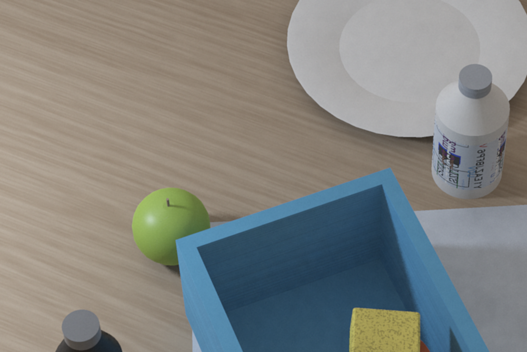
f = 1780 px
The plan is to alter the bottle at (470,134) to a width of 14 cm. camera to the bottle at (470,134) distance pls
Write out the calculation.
Actual size ~ 6.6 cm
Opposite edges: (434, 127), (506, 135)
Apparent size = sqrt((506 - 434)**2 + (135 - 127)**2) = 72 px
Distance from the camera = focal length * actual size / apparent size = 1780 * 6.6 / 72 = 163.2 cm
